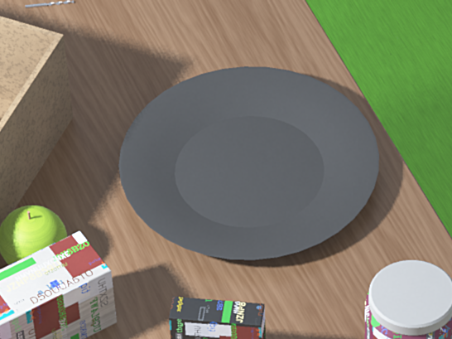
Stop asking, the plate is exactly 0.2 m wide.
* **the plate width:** 0.2 m.
